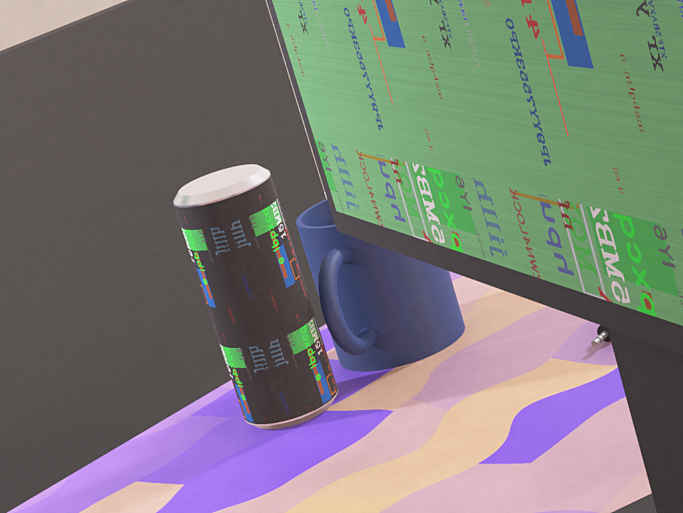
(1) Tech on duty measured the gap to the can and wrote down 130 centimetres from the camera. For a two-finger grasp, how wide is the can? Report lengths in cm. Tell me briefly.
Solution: 7 centimetres wide.
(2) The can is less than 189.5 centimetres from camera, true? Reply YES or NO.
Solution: YES
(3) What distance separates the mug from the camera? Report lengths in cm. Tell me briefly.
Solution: It's 136.9 centimetres away.
